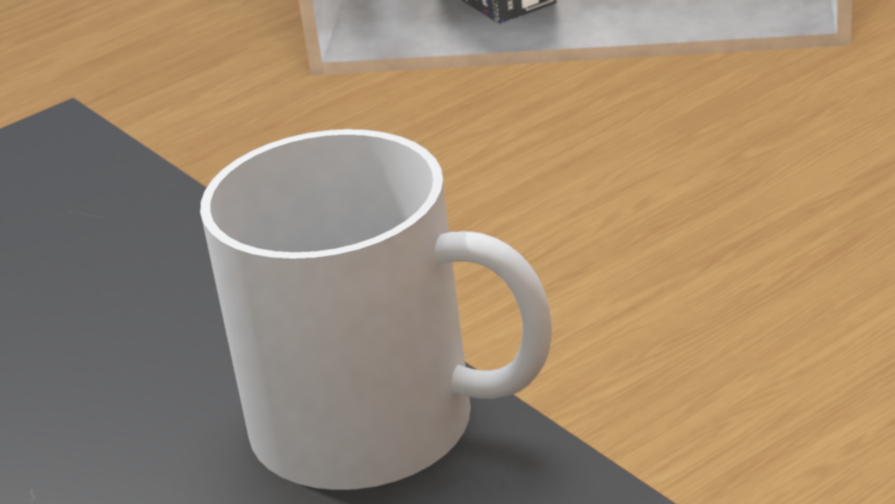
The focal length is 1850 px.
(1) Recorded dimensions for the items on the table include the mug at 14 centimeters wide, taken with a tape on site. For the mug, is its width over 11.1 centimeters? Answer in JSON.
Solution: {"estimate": true}
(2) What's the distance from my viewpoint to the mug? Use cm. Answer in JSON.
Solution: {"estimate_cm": 79.1}
